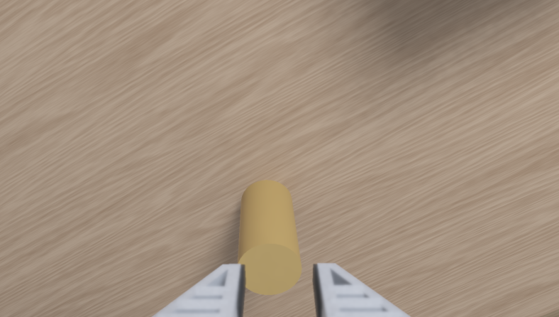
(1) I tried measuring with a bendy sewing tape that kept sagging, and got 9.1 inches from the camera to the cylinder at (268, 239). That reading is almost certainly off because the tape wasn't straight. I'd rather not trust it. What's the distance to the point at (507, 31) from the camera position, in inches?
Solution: ~9.9 inches.
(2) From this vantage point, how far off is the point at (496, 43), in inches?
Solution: ~10 inches.
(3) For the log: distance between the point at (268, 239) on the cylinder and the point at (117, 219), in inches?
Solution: ~4.8 inches.
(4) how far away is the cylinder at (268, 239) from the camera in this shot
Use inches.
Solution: ~9 inches.
